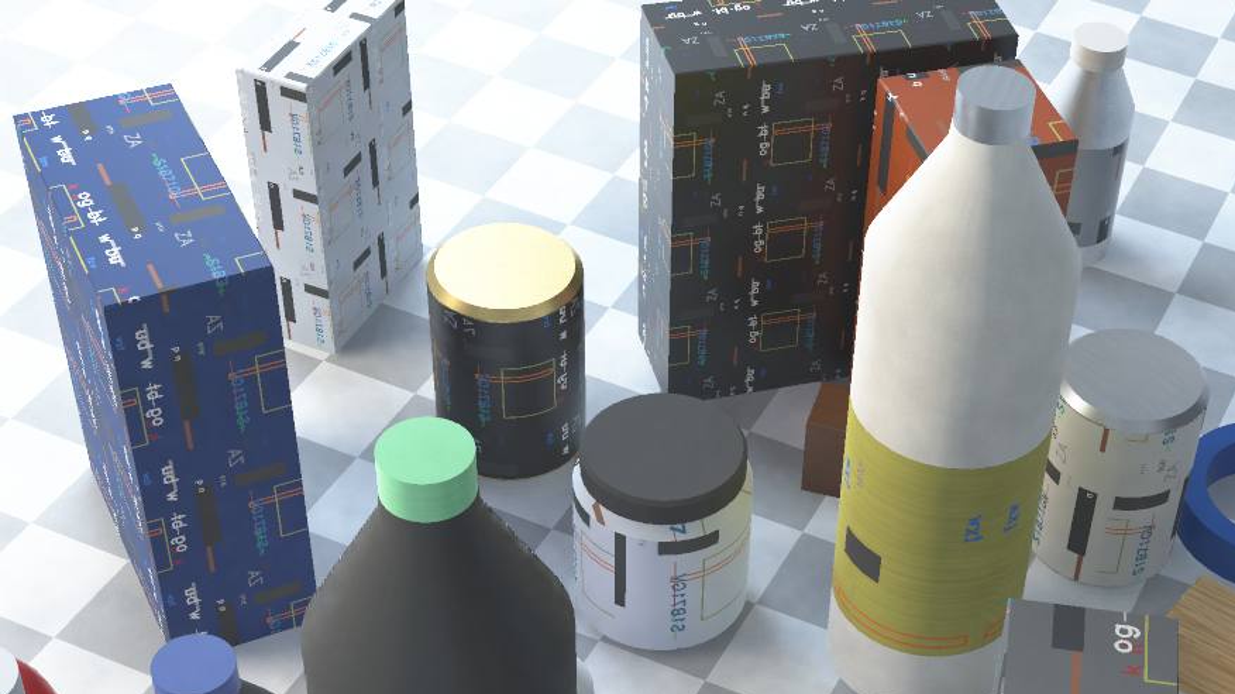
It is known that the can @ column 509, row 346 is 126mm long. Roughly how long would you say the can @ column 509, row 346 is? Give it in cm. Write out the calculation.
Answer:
True size ≈ 12.6 cm (as stated)
There's nothing to calculate: the length is 12.6 cm.
